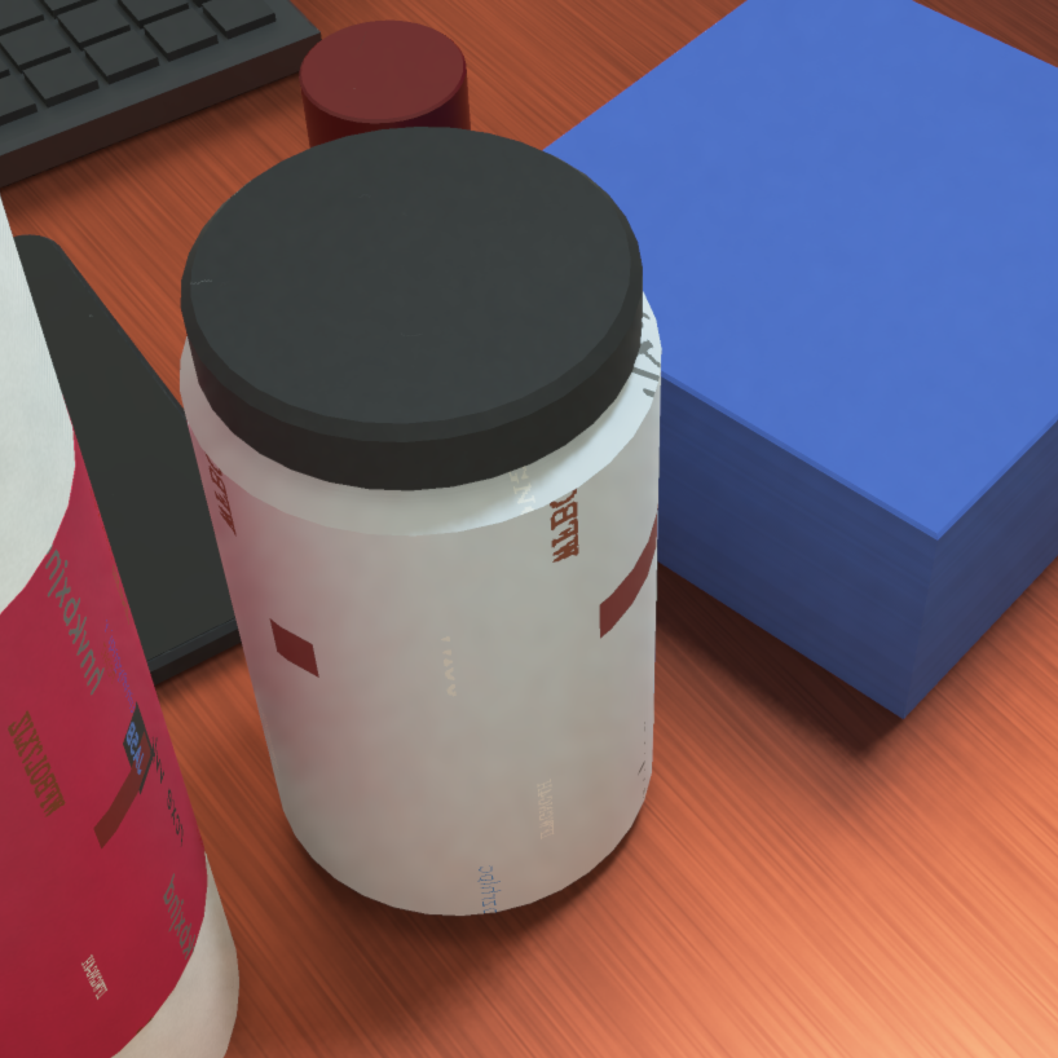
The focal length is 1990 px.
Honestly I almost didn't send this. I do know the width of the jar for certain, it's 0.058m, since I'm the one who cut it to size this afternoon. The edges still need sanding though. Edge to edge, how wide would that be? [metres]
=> 0.058
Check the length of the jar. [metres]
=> 0.116
